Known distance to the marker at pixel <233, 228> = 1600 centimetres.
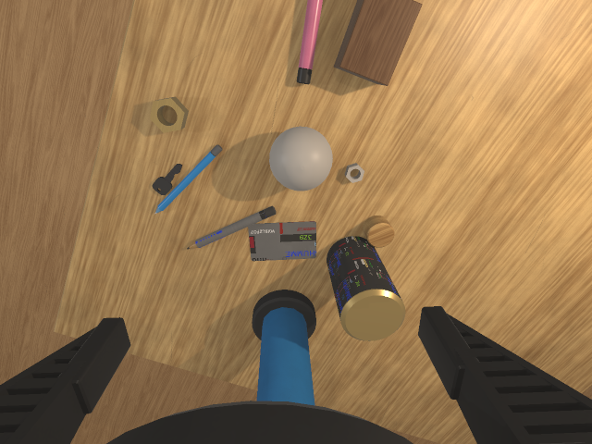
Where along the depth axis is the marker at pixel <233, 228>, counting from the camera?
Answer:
That 1600 centimetres doesn't fit this picture. I'd estimate 41 centimetres.
